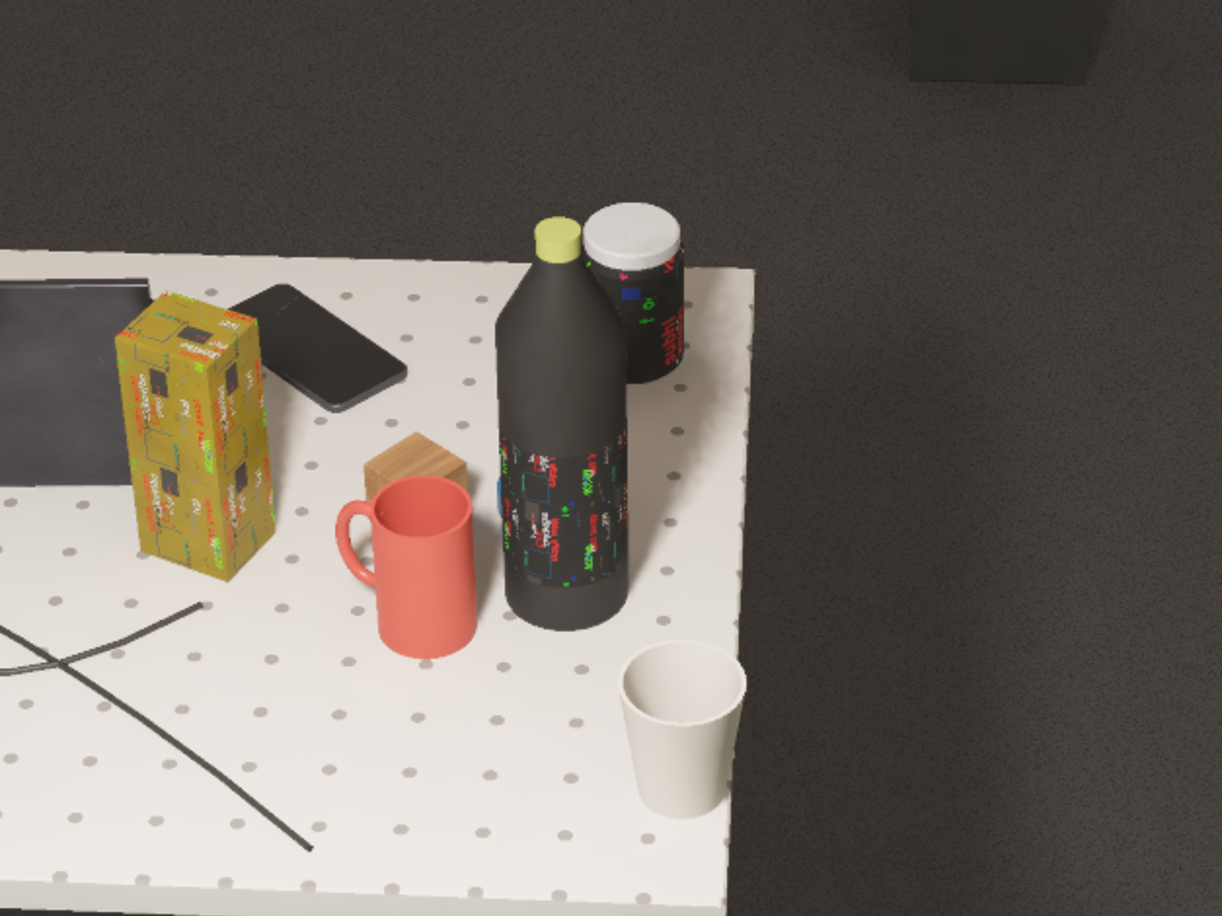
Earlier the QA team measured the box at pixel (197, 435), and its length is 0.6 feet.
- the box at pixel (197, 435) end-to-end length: 0.6 feet
